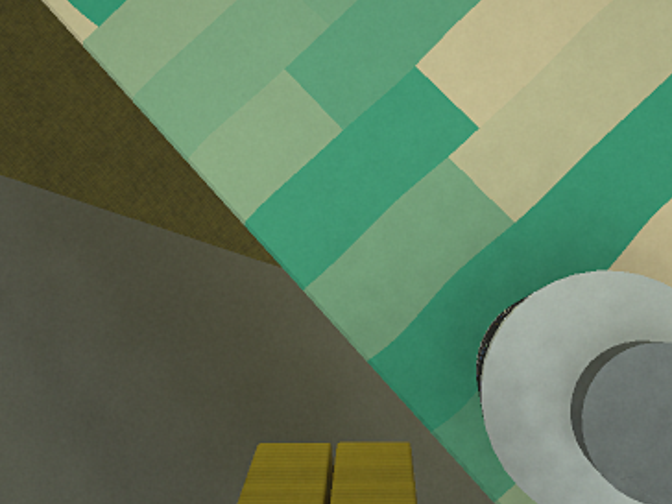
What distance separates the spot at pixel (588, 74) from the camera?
26.1 centimetres
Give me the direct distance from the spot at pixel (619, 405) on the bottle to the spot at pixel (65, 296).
33.7 centimetres
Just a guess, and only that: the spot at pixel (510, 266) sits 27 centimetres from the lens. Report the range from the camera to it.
25.8 centimetres
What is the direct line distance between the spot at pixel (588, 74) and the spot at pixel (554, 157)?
4 centimetres
